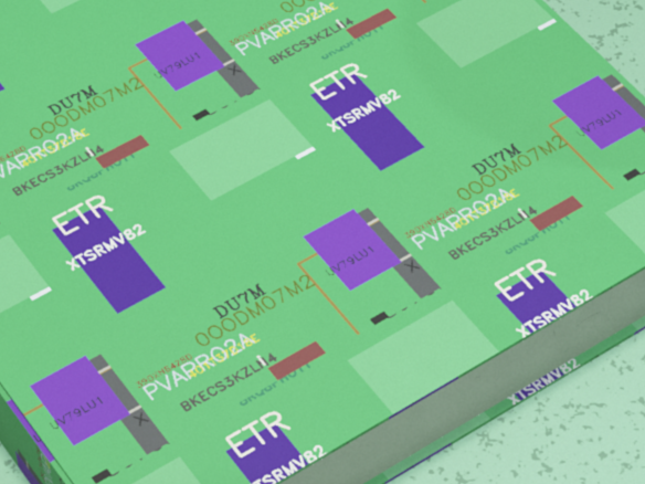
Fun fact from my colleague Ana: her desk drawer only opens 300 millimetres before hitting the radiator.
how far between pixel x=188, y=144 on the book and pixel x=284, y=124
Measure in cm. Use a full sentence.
Measured point to point, pixel x=188, y=144 on the book and pixel x=284, y=124 are 2 centimetres apart.

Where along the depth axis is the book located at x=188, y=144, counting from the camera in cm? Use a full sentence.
The camera sees the book located at x=188, y=144 at a depth of 43.6 centimetres.

